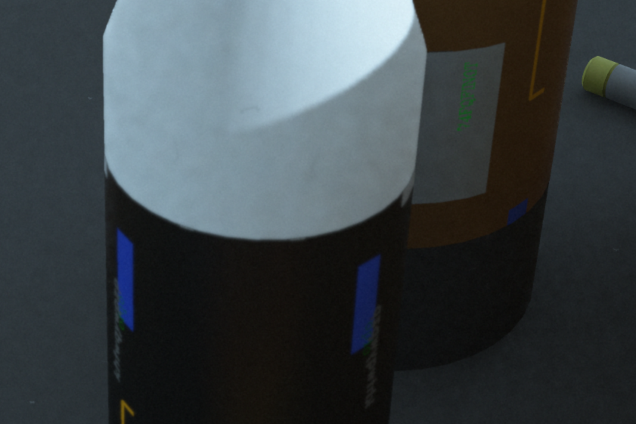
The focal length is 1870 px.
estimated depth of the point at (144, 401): 37 cm
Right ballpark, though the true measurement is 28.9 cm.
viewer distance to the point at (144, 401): 28.9 cm
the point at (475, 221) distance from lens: 36.1 cm
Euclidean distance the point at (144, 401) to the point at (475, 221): 9.6 cm
